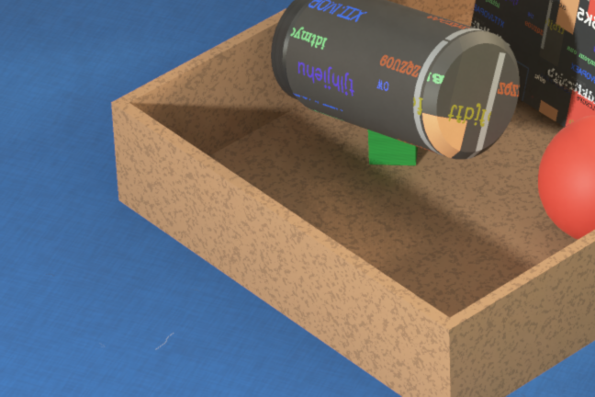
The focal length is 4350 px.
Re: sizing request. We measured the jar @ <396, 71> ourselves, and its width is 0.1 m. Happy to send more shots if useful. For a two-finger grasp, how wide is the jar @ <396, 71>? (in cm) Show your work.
Physical size = 10.0 cm (from the question)
So the width is 10.0 cm.
